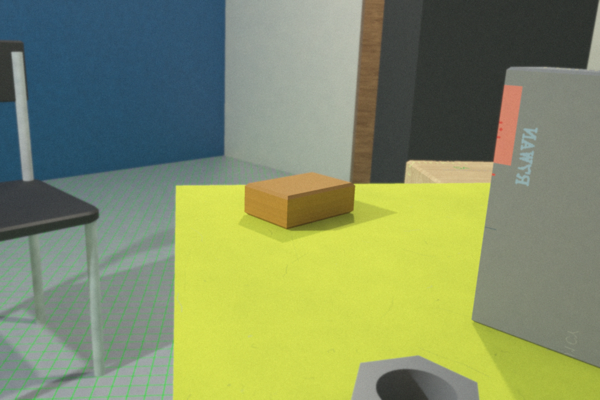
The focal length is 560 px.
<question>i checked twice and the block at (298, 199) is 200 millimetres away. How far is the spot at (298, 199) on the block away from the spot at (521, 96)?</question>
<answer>96 millimetres</answer>
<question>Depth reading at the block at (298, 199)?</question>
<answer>Depth: 200 millimetres.</answer>
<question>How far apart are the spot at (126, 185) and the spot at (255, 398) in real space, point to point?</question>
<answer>I get 2672 millimetres.</answer>
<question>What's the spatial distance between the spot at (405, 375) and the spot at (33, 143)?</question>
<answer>I get 2807 millimetres.</answer>
